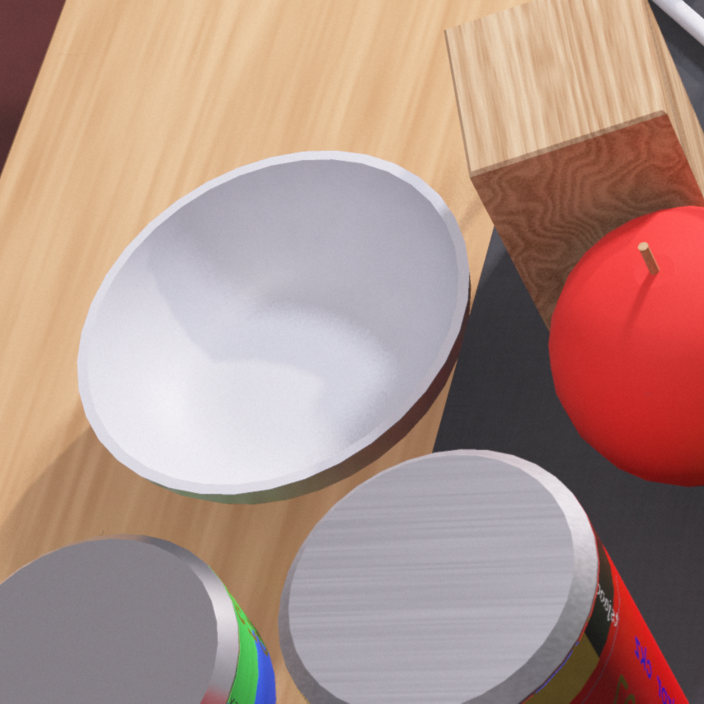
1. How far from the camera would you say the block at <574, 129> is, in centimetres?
Somewhere near 83 centimeters.
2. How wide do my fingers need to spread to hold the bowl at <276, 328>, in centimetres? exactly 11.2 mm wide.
I think there's been a mix-up: it looks like 11.2 centimeters, not 11.2 mm.
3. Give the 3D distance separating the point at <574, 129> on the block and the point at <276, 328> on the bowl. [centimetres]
~13.4 centimeters
